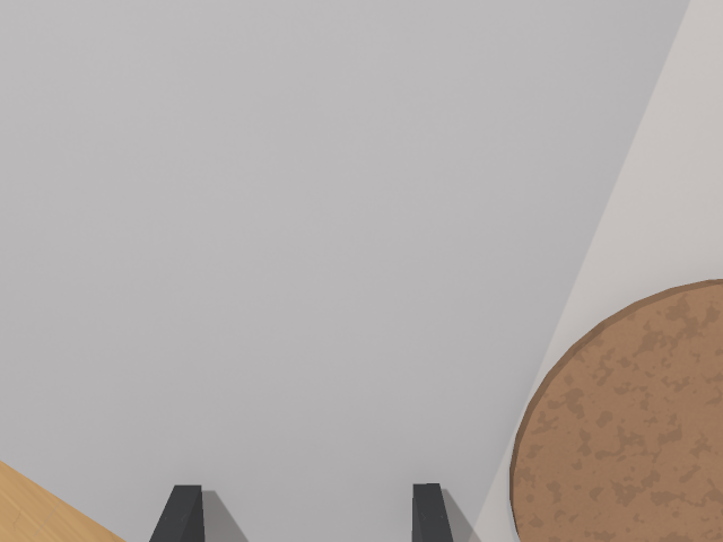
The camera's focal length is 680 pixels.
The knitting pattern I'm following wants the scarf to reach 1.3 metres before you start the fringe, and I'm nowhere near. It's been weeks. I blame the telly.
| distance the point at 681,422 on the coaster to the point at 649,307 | 0.028 metres |
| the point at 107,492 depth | 0.159 metres |
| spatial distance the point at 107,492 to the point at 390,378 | 0.072 metres |
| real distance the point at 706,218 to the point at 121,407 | 0.134 metres |
